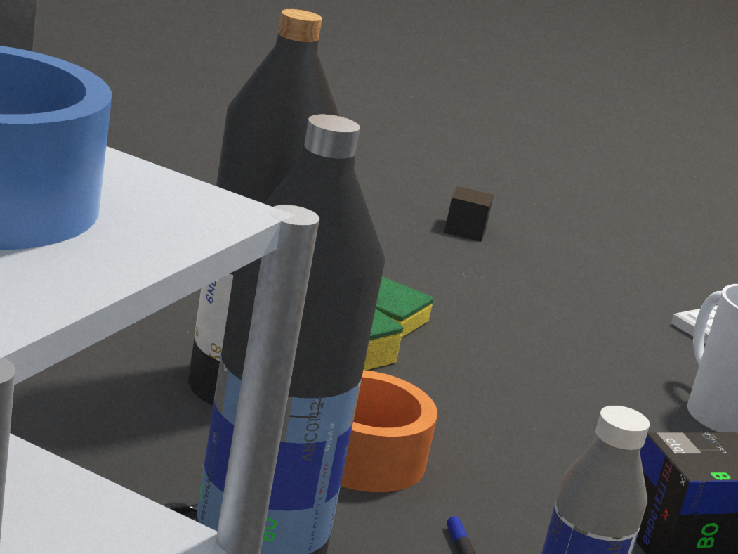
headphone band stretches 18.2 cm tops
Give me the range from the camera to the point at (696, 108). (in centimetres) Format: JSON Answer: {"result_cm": 225.6}
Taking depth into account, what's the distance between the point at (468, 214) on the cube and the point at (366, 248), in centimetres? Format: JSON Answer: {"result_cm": 73.3}
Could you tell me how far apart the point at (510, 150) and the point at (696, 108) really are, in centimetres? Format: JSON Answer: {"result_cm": 51.4}
